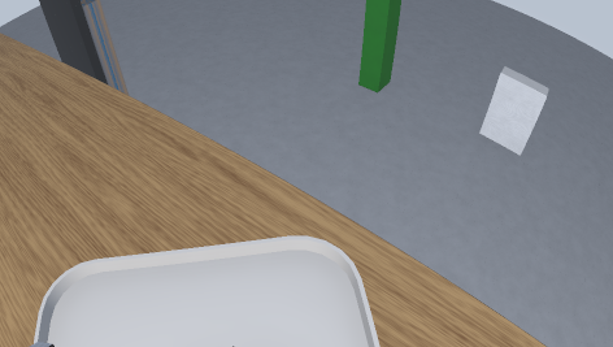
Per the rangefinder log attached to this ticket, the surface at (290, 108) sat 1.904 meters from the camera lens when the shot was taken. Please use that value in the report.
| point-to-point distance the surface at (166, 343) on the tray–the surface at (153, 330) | 0.011 meters. |
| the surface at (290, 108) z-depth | 1.904 meters. |
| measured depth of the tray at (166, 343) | 0.184 meters. |
